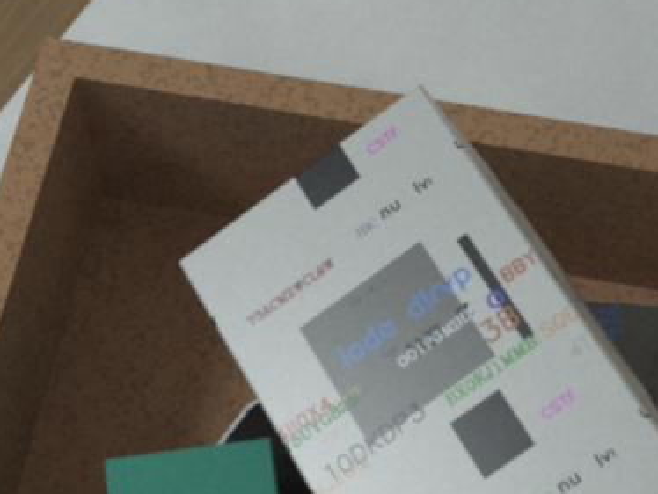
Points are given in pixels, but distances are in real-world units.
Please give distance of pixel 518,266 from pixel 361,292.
Straight-line distance, pixel 518,266 to pixel 361,292: 4.1 cm.
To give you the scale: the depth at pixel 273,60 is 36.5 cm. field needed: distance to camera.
Relative to the camera, pixel 273,60 sits at a depth of 36.5 cm.
